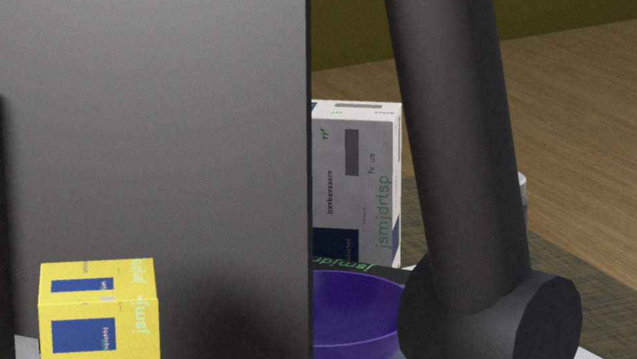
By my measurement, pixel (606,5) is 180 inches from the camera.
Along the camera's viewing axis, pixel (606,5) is 180 inches out.
